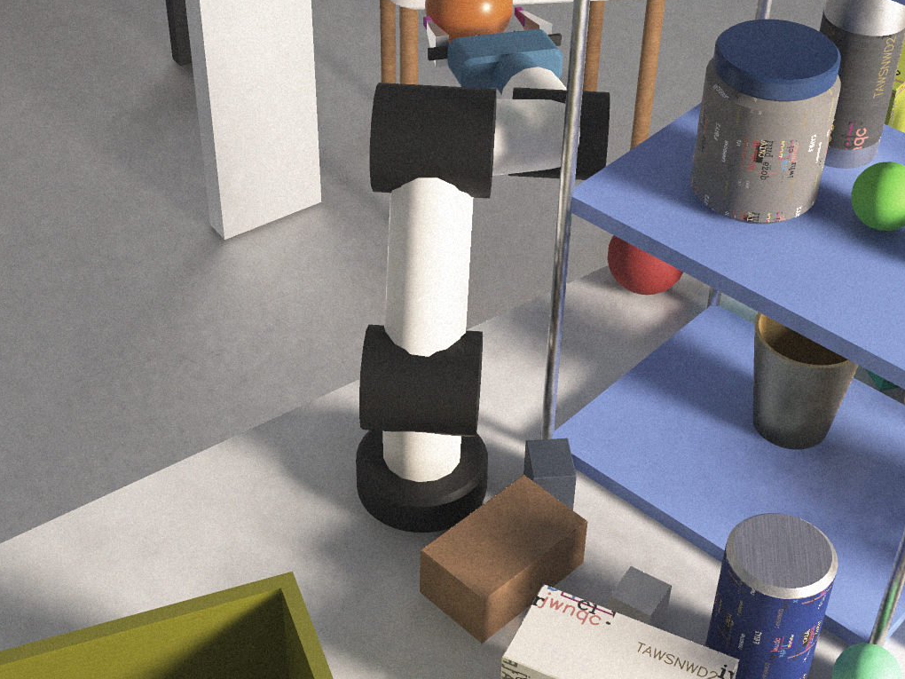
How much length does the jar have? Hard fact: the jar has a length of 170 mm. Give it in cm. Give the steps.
Actual size ≈ 17.0 cm, as given
So the length is 17.0 cm.
